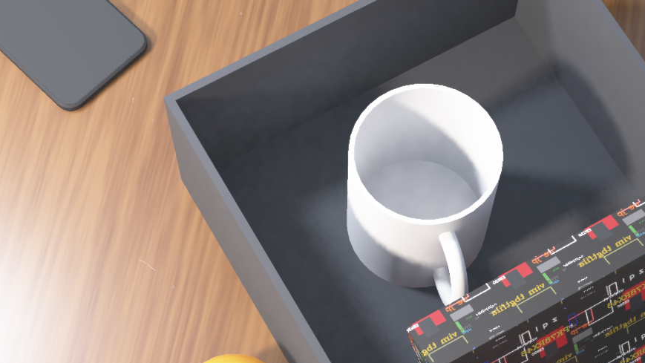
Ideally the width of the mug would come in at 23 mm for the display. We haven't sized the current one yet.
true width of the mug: 88 mm
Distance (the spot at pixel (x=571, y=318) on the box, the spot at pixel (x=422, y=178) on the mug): 199 mm
